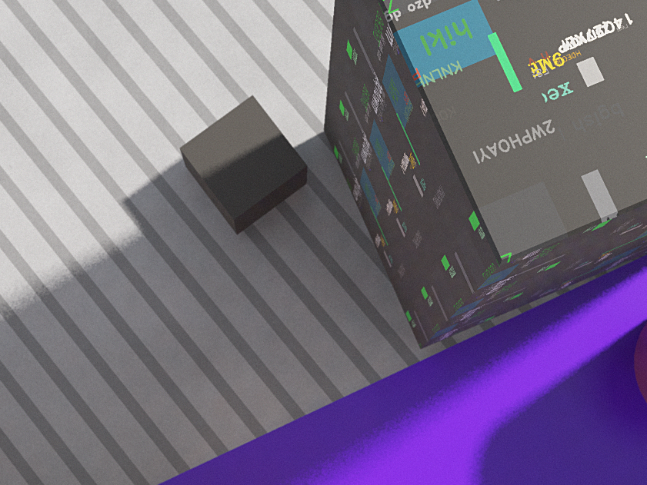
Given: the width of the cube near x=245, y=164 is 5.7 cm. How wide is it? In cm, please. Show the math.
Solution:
Actual span ≈ 5.7 cm (from the question)
So the width is 5.7 cm.
